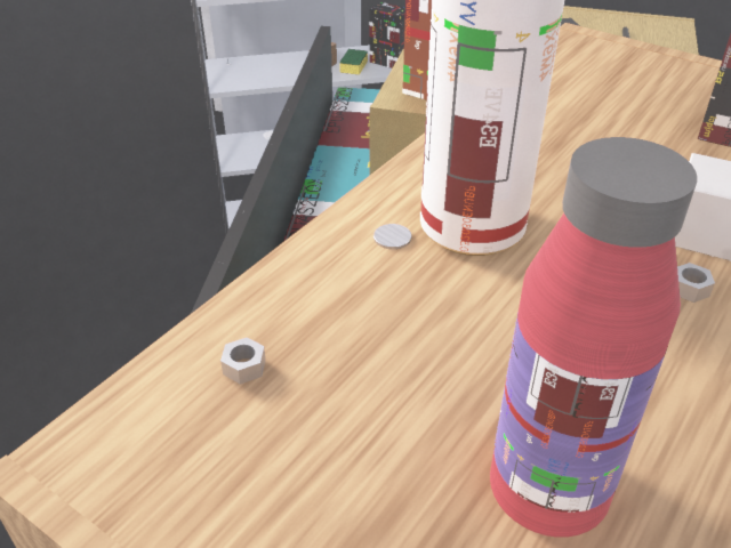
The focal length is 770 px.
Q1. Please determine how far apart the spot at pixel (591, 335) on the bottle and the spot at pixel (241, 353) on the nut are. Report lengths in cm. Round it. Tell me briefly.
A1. My estimate is 16 centimeters.

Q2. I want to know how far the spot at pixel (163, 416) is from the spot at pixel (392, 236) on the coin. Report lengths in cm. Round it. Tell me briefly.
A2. Roughly 14 centimeters in a straight line.

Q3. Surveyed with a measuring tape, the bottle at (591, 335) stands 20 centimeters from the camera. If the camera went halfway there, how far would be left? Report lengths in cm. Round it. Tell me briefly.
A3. That comes to 10 centimeters.

